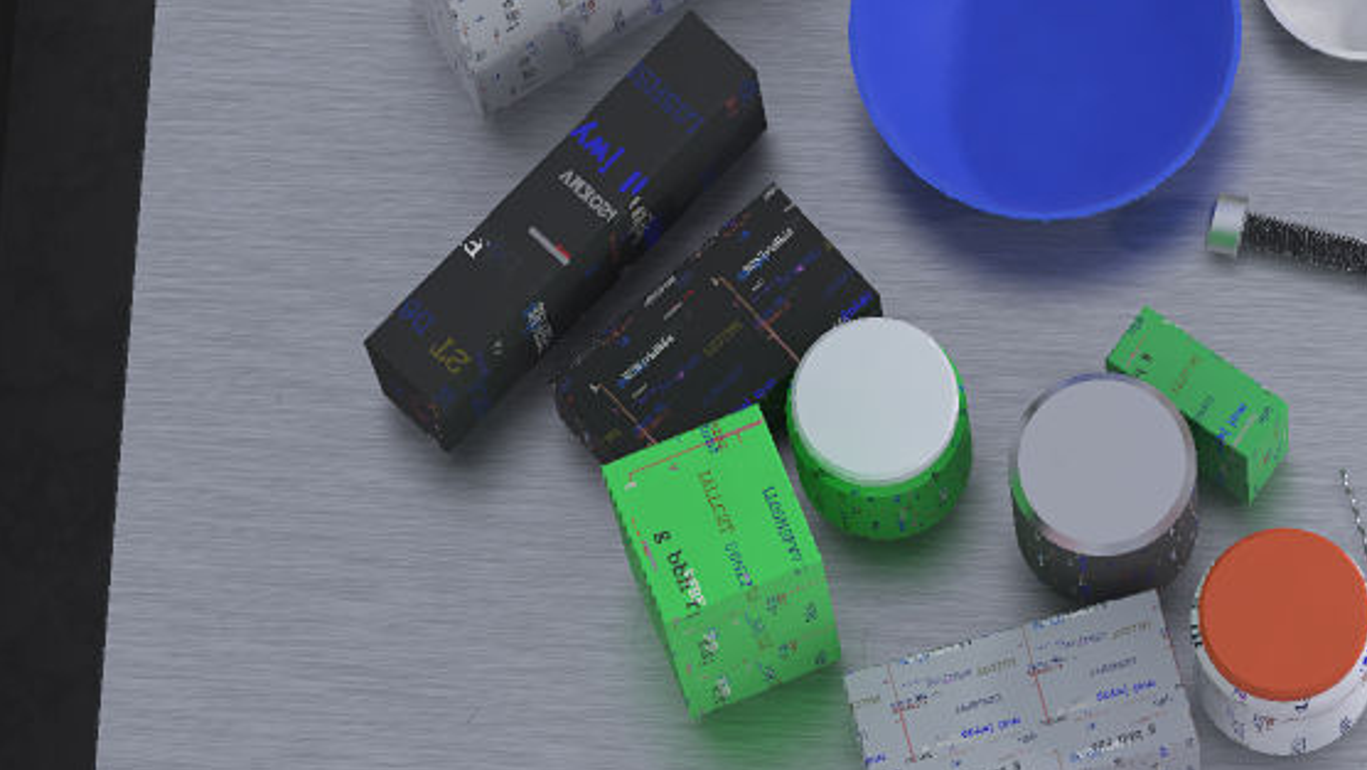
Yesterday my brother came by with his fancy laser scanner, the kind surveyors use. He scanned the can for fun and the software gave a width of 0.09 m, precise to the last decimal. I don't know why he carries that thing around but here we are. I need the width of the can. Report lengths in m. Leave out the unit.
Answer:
0.09
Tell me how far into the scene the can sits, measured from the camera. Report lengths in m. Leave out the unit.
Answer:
4.91
